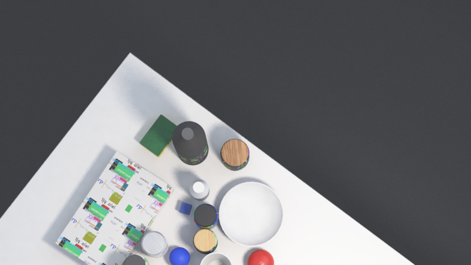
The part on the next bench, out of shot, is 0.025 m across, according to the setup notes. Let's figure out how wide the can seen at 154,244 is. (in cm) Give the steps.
Depth ≈ 348.2 cm
Endpoints: (145, 234), (164, 254)
Size in pixels = √((164 - 145)² + (254 - 234)²) = 28 px
Focal length ≈ 1310 px
True size = depth × size in pixels / focal length = 348.2 × 28 / 1310 = 7.4 cm
